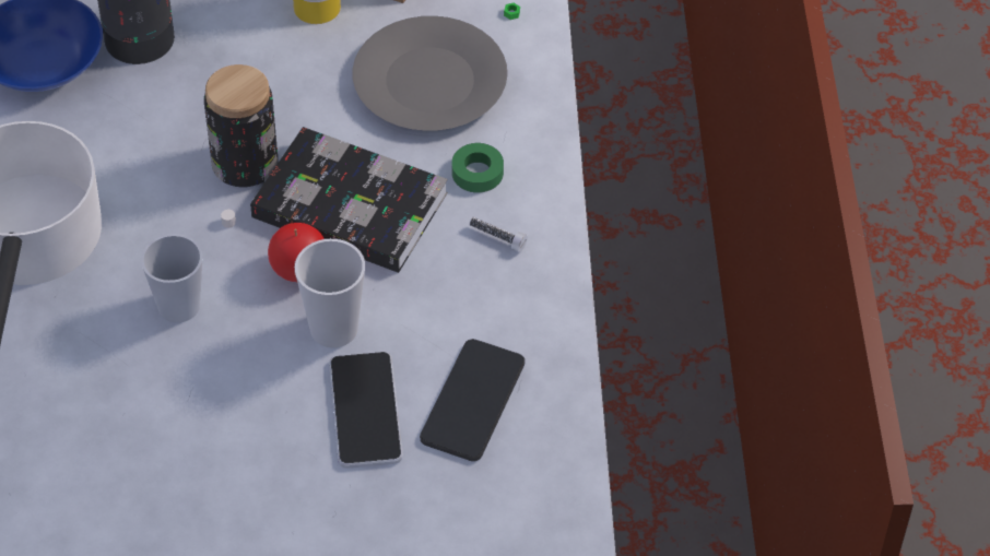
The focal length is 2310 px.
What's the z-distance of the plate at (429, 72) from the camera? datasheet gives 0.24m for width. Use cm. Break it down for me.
Physical span = 24.0 cm (from the question)
Endpoints: (353, 79), (506, 67)
Span in pixels = sqrt((506 - 353)^2 + (79 - 67)^2) = 153 px
Distance = focal length * physical span / span in pixels = 2310 * 24.0 / 153 = 362.4 cm
